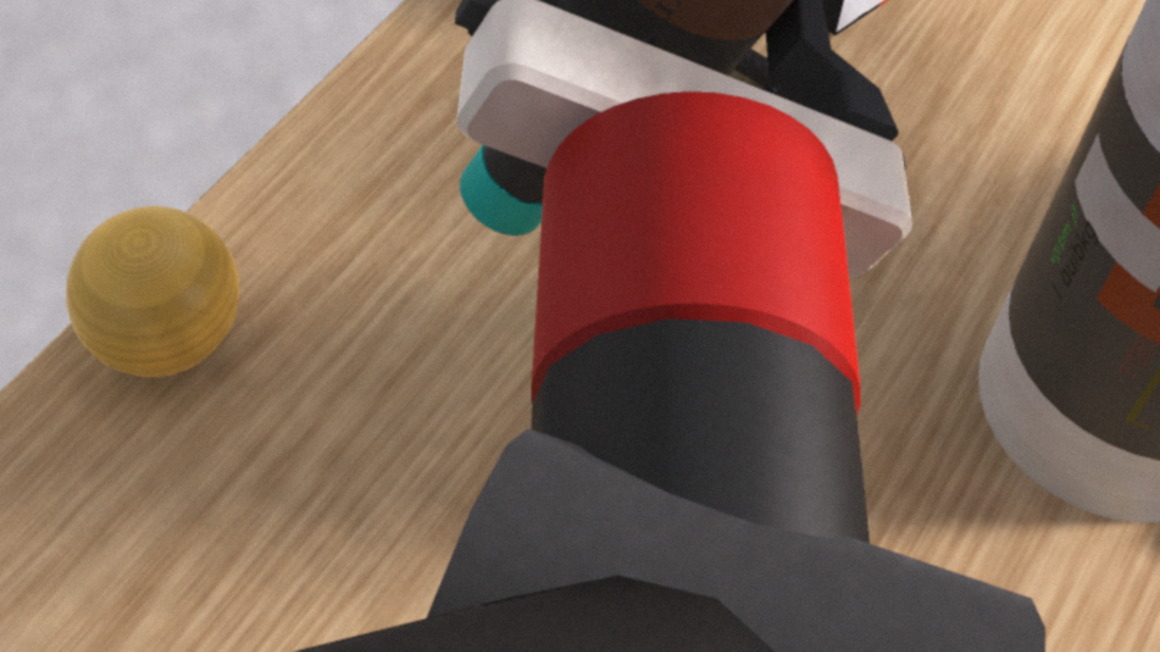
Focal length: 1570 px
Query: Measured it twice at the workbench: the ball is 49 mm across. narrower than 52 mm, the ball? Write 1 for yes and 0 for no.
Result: 1
